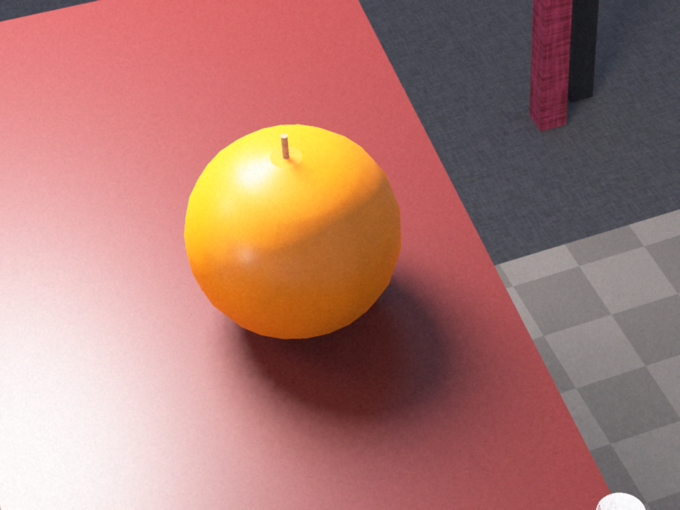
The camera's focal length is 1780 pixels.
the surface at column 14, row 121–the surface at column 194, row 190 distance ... 15.5 centimetres
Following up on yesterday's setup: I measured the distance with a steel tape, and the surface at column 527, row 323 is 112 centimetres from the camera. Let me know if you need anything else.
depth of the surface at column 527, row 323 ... 112 centimetres
